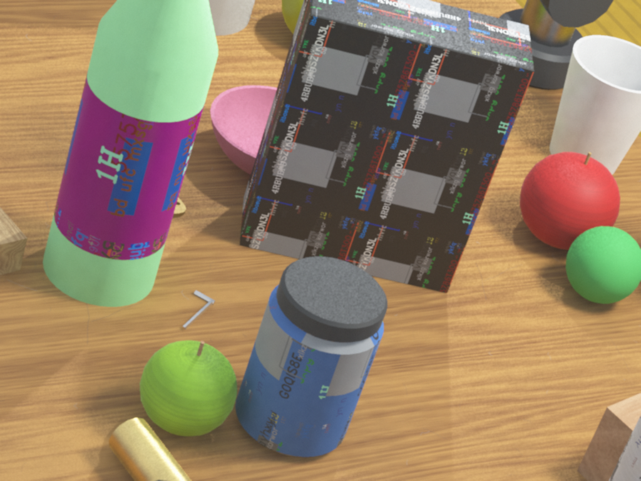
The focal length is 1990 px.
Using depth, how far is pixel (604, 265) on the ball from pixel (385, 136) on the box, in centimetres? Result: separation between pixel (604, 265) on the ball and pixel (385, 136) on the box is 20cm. 20 cm
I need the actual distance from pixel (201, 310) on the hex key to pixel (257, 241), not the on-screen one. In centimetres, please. 9.2 cm
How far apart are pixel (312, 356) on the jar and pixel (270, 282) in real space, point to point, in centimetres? 19.8 cm
